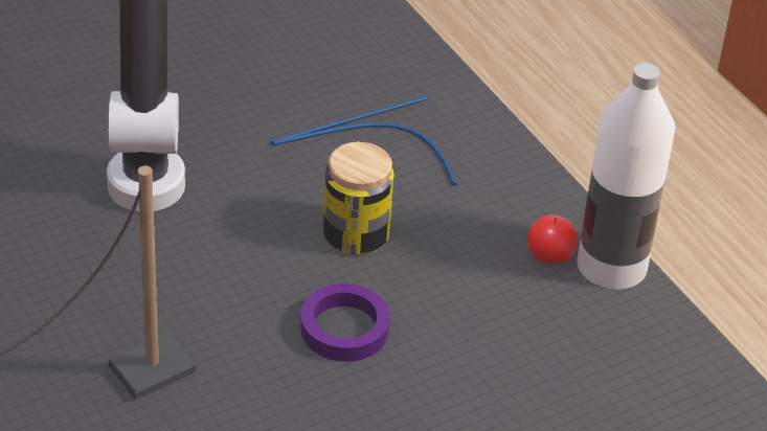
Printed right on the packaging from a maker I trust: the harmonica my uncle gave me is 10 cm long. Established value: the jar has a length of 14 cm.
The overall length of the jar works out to 14 cm.
